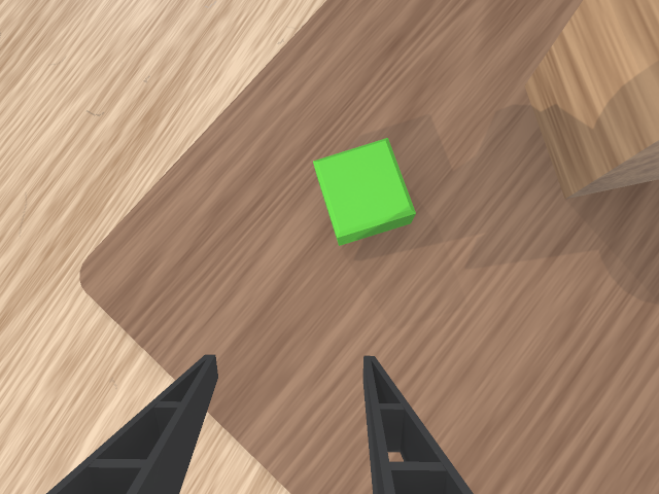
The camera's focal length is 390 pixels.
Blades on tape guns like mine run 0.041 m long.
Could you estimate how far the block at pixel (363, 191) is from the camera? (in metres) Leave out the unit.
0.121
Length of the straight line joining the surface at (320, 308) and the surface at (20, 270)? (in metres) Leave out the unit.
0.112
